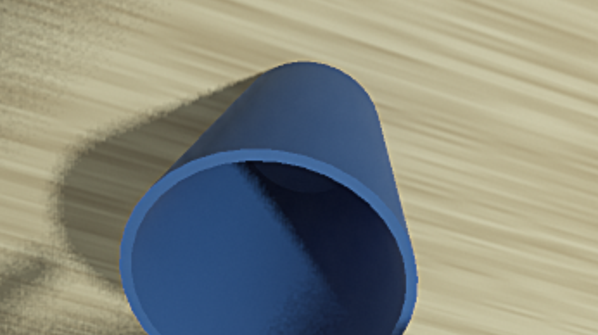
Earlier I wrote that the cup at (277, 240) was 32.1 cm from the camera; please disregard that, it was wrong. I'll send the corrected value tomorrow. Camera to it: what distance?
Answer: 26.1 cm
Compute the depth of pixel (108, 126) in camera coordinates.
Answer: 28.9 cm
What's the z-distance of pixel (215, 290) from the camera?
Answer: 23 cm
